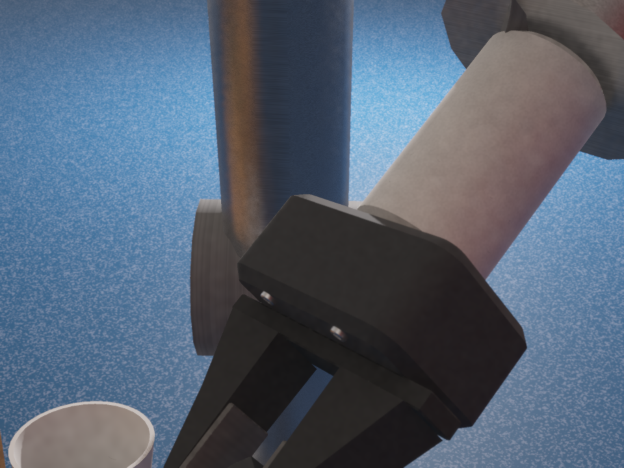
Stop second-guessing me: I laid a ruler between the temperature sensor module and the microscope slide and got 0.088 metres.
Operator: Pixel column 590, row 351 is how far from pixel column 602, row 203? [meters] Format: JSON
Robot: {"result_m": 0.383}
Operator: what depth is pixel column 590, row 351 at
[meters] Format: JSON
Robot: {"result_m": 0.922}
